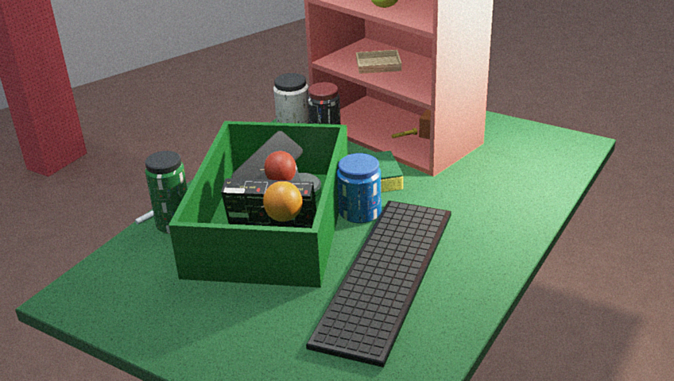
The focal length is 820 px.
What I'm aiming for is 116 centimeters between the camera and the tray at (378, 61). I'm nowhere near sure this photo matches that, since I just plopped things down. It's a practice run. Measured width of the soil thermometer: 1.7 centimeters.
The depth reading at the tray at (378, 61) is 183 centimeters.
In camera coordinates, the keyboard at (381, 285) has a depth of 141 centimeters.
